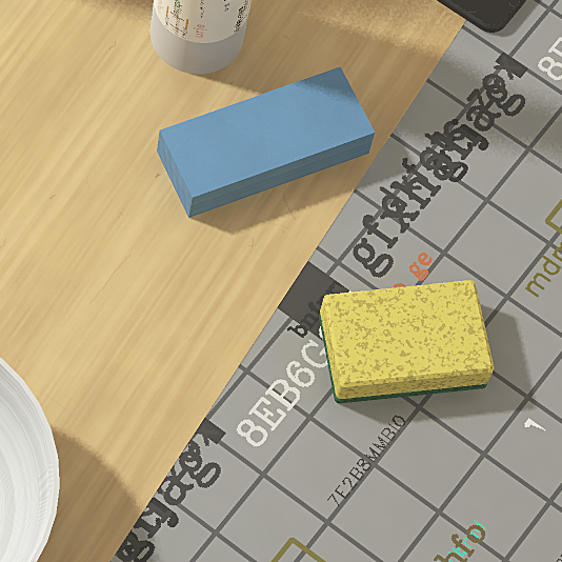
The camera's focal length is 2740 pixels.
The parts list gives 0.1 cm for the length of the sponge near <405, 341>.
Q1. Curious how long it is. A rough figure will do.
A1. 0.1 cm can't be right. It looks like about 0.1 meters.

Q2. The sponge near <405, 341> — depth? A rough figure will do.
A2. 1.6 meters

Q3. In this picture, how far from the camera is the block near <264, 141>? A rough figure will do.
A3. 1.7 meters

